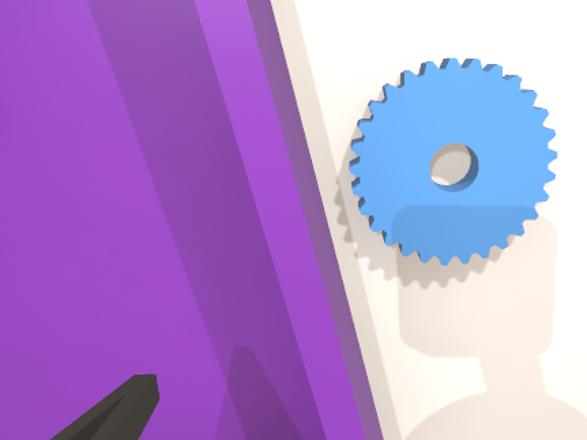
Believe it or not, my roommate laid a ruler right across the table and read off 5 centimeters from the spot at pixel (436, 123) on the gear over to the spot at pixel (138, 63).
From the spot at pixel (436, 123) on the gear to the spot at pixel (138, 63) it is 5 centimeters.
